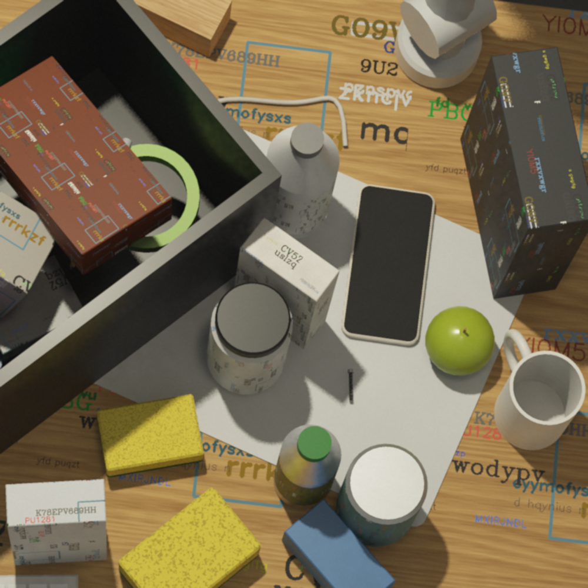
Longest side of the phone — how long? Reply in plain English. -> It comes to about 15 centimeters.
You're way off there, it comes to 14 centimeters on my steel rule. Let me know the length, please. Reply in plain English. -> It's 14 centimeters.
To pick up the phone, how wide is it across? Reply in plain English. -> 7 centimeters wide.
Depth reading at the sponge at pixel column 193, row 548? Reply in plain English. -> The camera is 211 centimeters from the sponge at pixel column 193, row 548.
